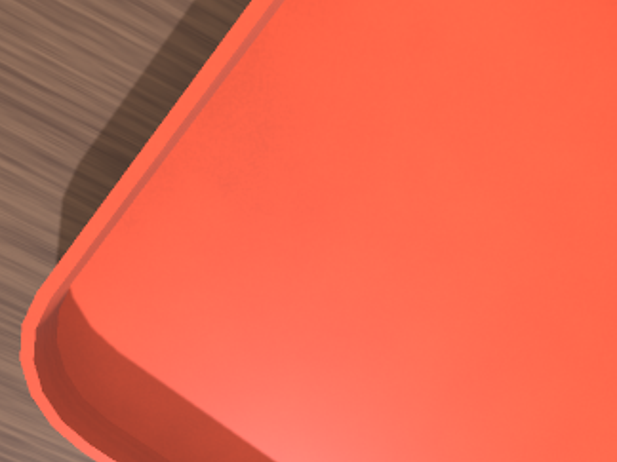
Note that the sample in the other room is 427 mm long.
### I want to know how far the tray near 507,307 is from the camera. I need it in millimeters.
155

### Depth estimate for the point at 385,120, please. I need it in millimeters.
148

